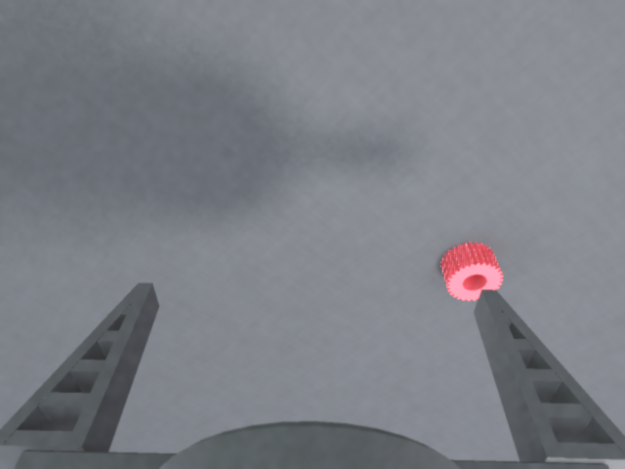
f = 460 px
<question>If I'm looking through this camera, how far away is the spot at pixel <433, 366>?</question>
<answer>30.3 cm</answer>
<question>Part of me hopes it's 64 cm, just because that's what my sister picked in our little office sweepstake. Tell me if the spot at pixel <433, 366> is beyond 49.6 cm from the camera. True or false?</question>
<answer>false</answer>
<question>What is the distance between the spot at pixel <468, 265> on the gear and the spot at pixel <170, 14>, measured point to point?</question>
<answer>16.6 cm</answer>
